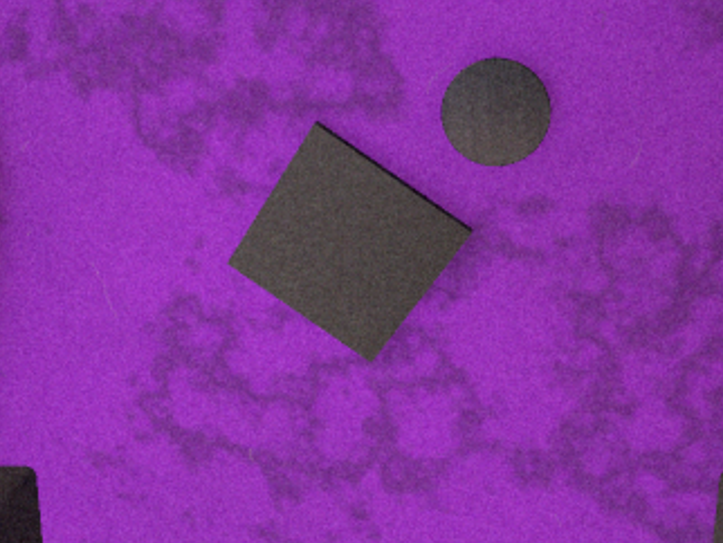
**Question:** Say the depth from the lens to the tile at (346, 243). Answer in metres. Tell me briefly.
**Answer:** Roughly 0.2 m.

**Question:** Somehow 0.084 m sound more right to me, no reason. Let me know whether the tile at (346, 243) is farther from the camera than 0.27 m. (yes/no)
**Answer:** no

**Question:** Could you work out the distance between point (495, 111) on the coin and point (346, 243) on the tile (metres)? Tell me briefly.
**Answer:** Just about 0.051 m.

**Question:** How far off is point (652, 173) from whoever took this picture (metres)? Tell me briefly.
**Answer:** Looks like 0.178 m.

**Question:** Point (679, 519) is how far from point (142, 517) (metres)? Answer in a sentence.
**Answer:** It's about 0.163 m.

